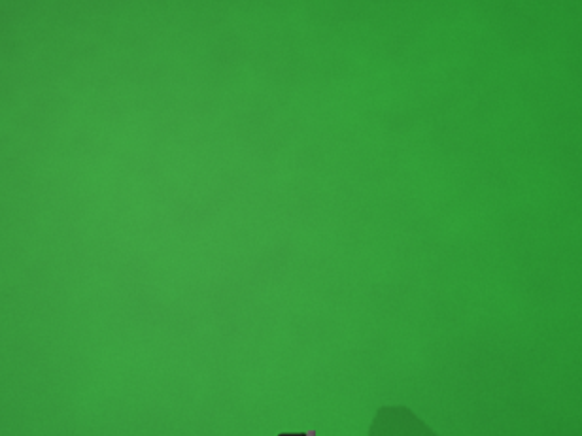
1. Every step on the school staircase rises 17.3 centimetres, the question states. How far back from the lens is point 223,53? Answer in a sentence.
I'd estimate 20.5 centimetres.
